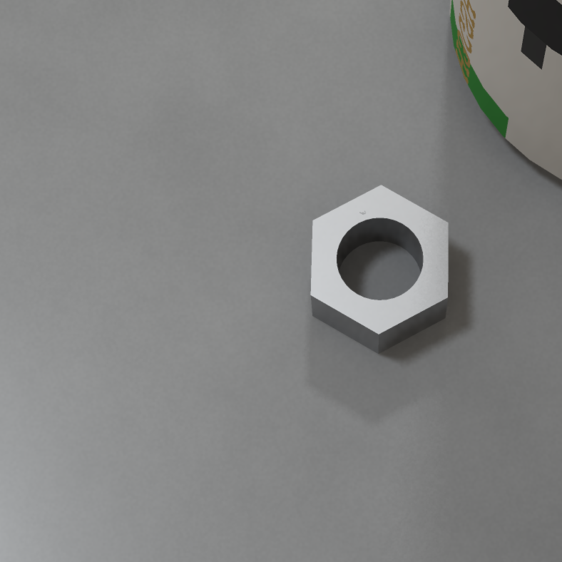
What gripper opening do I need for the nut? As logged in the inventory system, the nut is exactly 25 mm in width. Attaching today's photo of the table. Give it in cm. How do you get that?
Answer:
Actual span = 2.5 cm, as given
No estimate is needed, so the answer is 2.5 cm.
